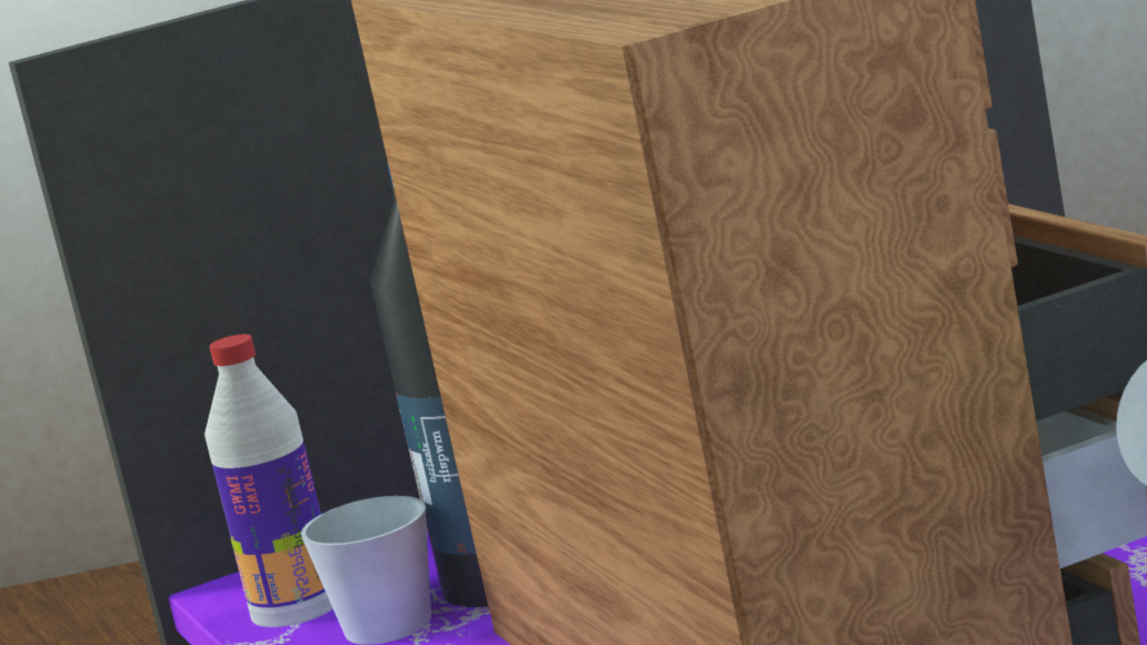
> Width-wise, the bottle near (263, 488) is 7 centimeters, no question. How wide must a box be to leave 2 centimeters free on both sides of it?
11 centimeters
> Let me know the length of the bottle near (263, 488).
22 centimeters
